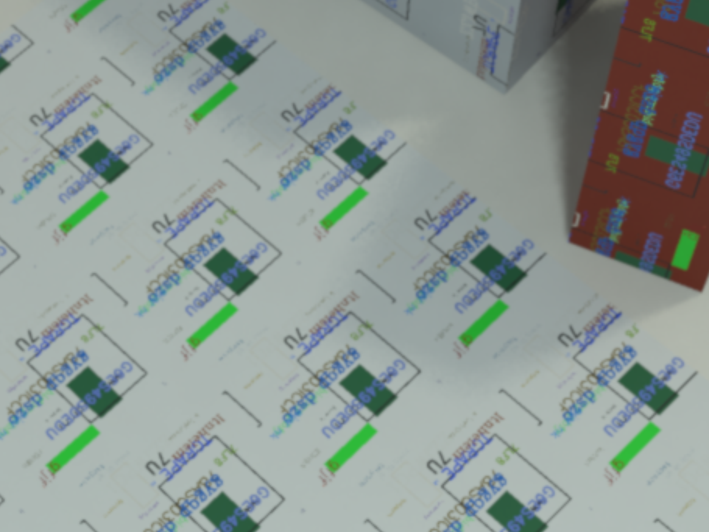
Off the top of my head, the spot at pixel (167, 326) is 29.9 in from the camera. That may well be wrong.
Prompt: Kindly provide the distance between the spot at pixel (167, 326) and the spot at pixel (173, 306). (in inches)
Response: 0.3 in

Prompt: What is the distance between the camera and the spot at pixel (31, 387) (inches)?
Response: 20.9 in

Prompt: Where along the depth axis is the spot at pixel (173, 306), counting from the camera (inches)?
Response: 21.5 in

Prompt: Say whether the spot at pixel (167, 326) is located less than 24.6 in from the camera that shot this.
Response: yes

